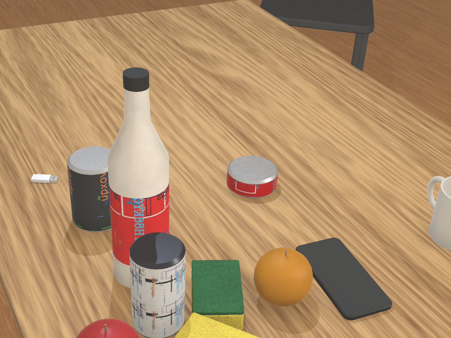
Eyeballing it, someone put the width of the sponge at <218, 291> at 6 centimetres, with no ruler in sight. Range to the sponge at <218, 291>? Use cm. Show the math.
Real span ≈ 6.5 cm
Opposite edges: (191, 295), (242, 295)
Span in the image = 242 − 191 = 51 px
Focal length ≈ 670 px
Distance from the camera = focal length × real span / span in the image = 670 × 6.5 / 51 = 85.4 cm
